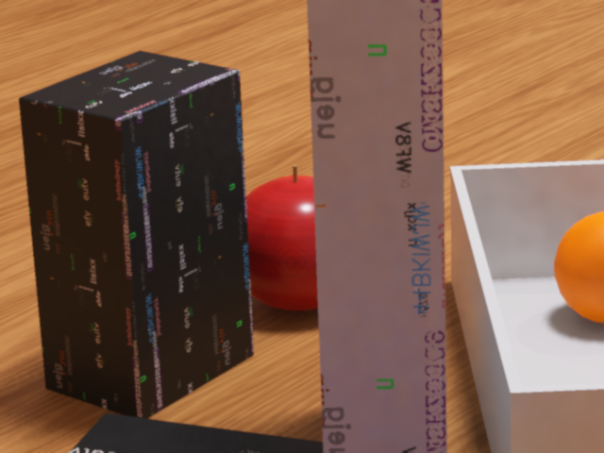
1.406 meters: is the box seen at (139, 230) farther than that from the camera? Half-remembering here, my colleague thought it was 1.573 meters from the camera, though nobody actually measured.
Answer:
No
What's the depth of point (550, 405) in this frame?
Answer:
0.934 meters
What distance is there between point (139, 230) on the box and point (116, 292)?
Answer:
0.037 meters
